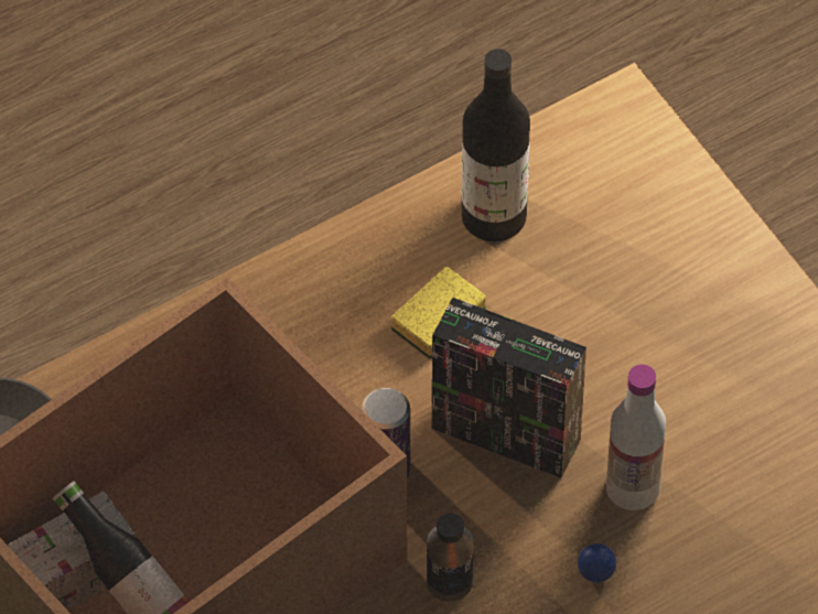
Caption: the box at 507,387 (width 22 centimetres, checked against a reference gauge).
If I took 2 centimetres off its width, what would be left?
20 centimetres.

